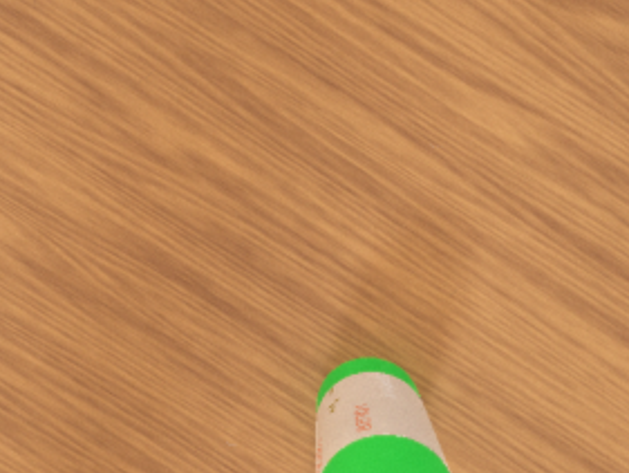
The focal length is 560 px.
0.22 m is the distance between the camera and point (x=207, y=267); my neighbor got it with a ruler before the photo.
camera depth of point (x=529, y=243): 0.218 m
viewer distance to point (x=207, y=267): 0.22 m
